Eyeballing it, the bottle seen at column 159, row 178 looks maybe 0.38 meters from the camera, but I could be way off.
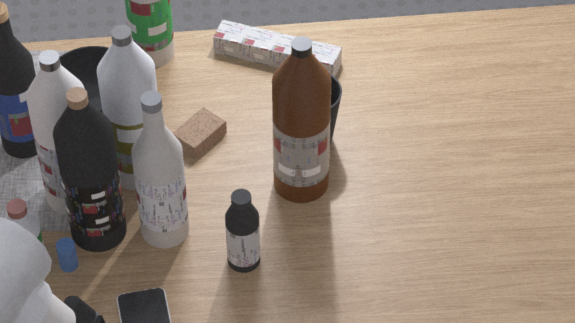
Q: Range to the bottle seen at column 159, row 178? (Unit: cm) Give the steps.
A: Real size ≈ 7.4 cm
Opposite edges: (133, 171), (183, 167)
Apparent size = √((183 - 133)² + (171 - 167)²) = 50 px
Focal length ≈ 1520 px
Depth = focal length · real size / apparent size = 1520 · 7.4 / 50 = 225.0 cm
